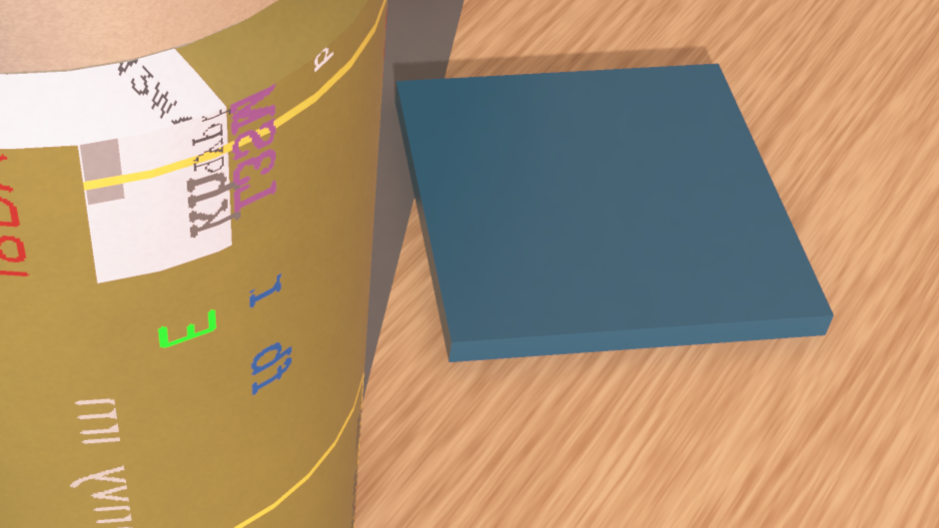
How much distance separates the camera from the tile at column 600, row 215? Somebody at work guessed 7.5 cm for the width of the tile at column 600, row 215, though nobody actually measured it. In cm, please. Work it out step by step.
True span: about 7.8 cm
Opposite edges: (419, 222), (778, 196)
Span in the image = sqrt((778 - 419)^2 + (222 - 196)^2) = 360 px
Focal length: about 1430 px
Distance = focal length * true span / span in the image = 1430 * 7.8 / 360 = 31.0 cm
